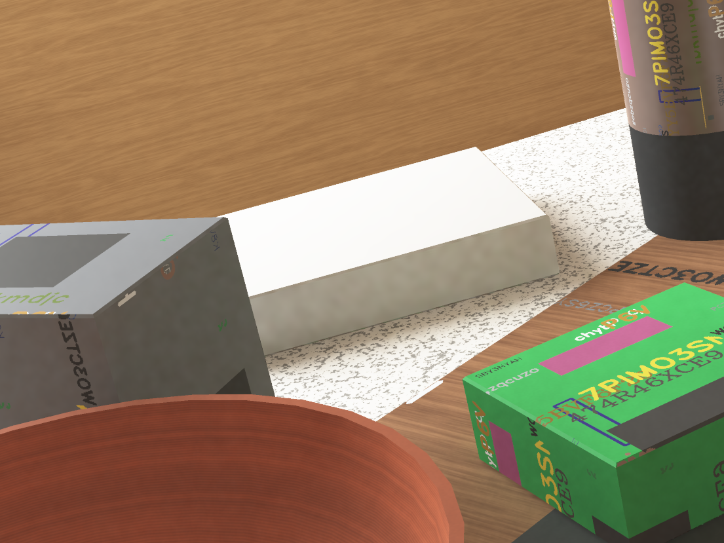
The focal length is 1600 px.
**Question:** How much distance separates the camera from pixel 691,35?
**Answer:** Its depth is about 0.54m.

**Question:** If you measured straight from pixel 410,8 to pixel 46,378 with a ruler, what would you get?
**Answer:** Close to 2.342m.

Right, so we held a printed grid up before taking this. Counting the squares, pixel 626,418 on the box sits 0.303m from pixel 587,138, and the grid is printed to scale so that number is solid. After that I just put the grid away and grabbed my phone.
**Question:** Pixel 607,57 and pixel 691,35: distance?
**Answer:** 2.163m

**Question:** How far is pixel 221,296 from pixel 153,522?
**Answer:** 0.079m

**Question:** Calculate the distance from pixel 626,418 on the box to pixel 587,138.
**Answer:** It's 0.303m, as stated.

